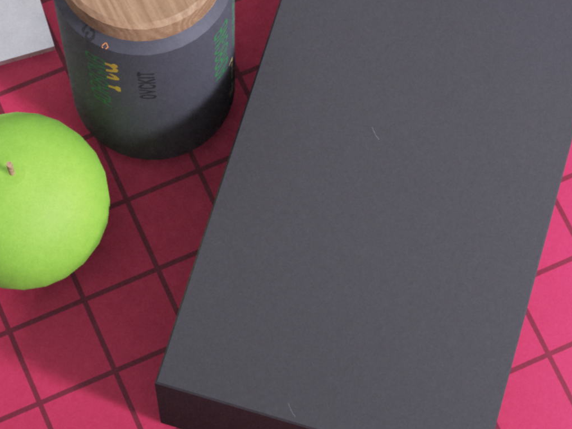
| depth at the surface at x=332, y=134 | 33.2 inches |
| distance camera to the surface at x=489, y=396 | 31.8 inches |
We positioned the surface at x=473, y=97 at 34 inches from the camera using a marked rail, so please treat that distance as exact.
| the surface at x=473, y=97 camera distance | 34 inches |
